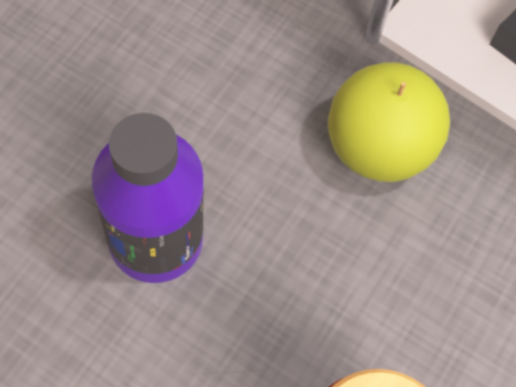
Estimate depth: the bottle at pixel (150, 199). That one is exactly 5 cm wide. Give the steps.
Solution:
Real span = 5.0 cm (your figure)
Edges: (95, 197), (202, 197)
Span in the image = 202 - 95 = 107 px
Focal length ~ 870 px
Distance from the camera = focal length * real span / span in the image = 870 * 5.0 / 107 = 40.7 cm
